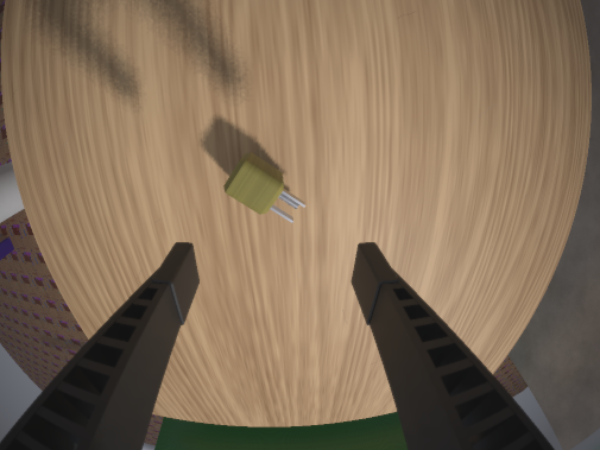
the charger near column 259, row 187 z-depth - 145 mm.
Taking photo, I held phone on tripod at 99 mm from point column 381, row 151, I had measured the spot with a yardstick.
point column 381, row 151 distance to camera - 99 mm.
